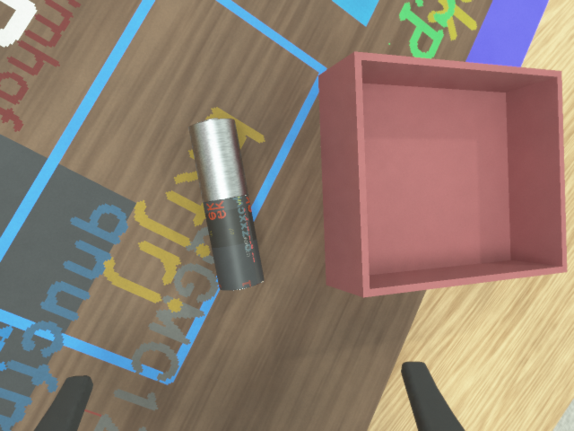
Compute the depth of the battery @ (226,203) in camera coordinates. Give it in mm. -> Around 172 millimeters.
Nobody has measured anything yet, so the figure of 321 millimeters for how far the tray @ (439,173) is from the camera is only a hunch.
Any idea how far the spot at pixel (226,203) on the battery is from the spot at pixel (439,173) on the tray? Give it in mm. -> Around 113 millimeters.
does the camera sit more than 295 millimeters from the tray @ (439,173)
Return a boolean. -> False
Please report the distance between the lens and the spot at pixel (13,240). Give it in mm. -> Around 163 millimeters.
